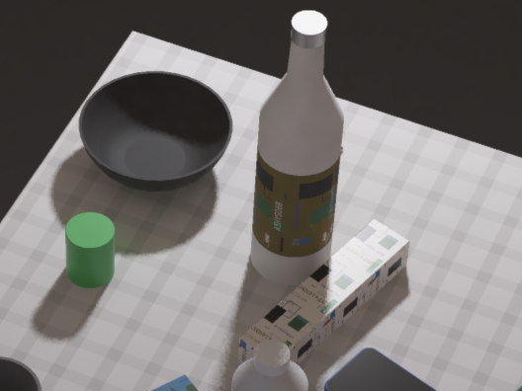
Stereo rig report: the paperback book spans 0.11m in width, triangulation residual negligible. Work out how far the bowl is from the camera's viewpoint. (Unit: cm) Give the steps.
Real size ≈ 14.8 cm
Endpoints: (79, 131), (231, 131)
Size in pixels = 231 - 79 = 152 px
Focal length ≈ 2410 px
Distance from the camera = focal length * real size / size in pixels = 2410 * 14.8 / 152 = 234.7 cm
